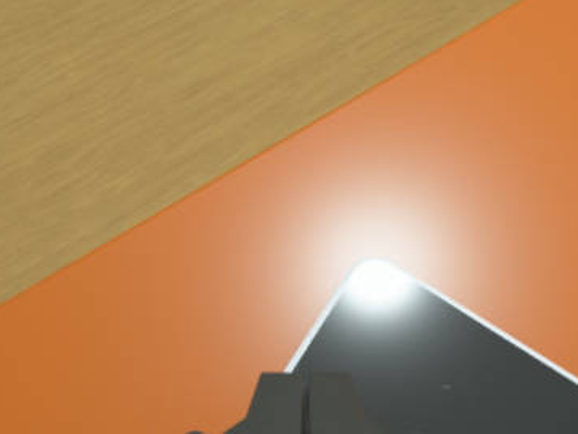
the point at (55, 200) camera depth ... 89 cm
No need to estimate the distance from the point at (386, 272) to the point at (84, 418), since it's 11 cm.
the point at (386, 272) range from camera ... 19.8 cm
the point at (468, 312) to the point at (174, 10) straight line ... 92.3 cm
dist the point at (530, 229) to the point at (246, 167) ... 10.8 cm
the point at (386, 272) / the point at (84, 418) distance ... 11 cm
